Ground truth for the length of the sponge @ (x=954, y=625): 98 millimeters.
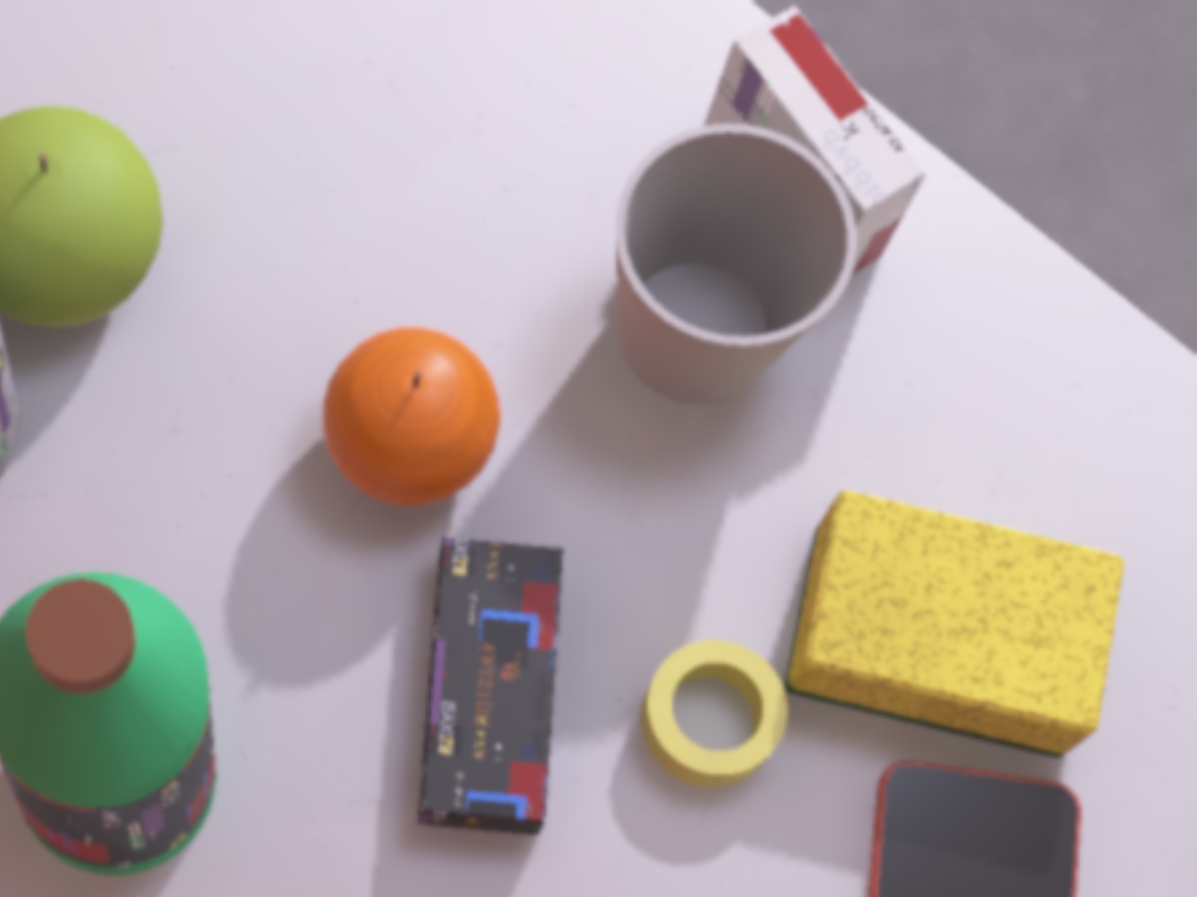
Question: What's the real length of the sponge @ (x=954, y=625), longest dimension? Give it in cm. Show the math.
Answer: Actual span = 9.8 cm (given)
So the length is 9.8 cm.
